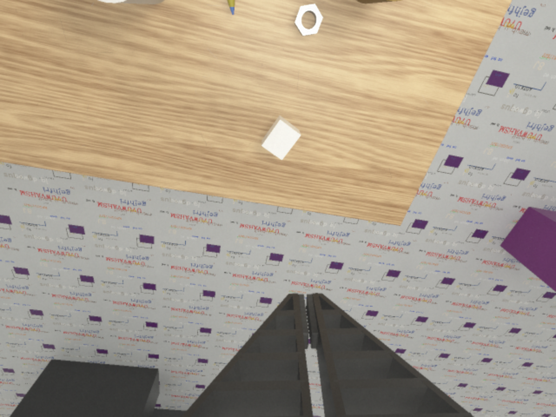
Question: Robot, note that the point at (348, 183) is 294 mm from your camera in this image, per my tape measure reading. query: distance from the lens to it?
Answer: 294 mm

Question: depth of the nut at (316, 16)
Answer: 211 mm

